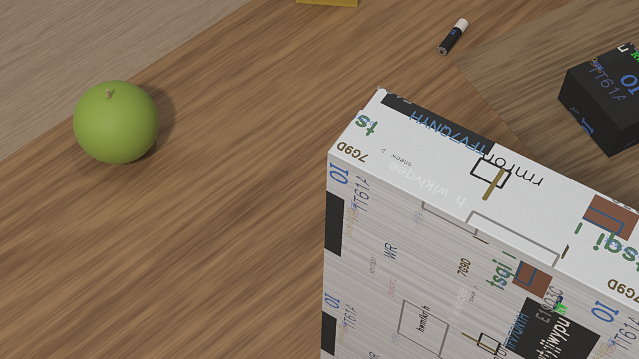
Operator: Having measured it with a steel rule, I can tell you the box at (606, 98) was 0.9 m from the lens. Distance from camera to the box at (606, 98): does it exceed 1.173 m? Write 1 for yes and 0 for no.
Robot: 0
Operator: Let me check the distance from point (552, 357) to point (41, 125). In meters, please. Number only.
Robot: 1.463
